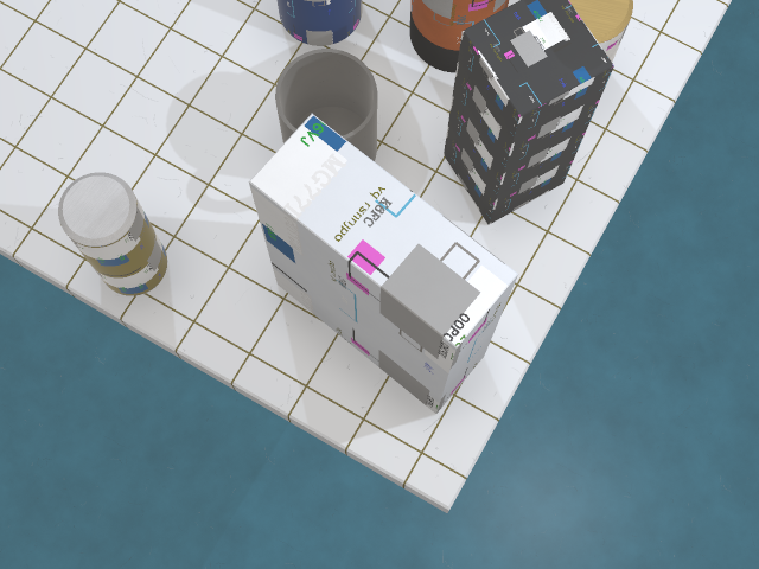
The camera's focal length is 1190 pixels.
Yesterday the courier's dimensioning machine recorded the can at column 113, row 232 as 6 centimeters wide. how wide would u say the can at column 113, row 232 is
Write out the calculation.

True size = 6.0 cm (given)
Answer: 6.0 cm
